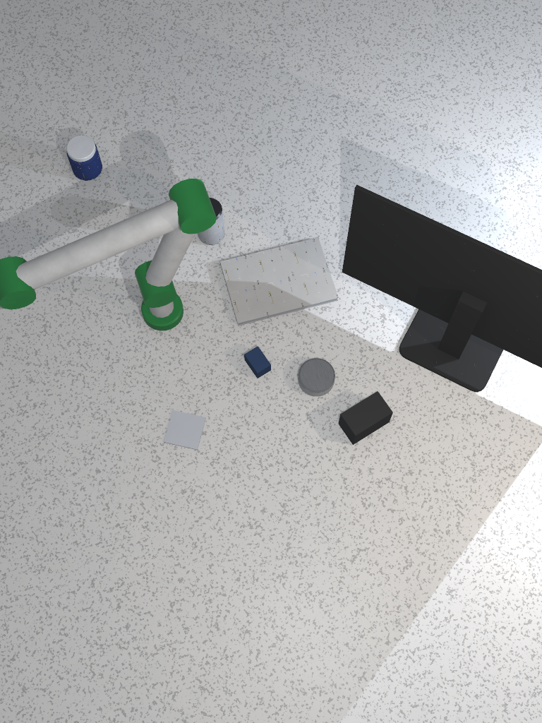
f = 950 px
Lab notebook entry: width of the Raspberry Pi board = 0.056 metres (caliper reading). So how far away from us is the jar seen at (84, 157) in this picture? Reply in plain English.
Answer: The camera is separated from the jar seen at (84, 157) by 2.33 metres.
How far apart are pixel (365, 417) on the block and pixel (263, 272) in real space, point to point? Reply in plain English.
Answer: Pixel (365, 417) on the block and pixel (263, 272) are 0.45 metres apart.
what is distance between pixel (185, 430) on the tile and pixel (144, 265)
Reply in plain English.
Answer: In the real scene, pixel (185, 430) on the tile and pixel (144, 265) are separated by 0.38 metres, point to point.
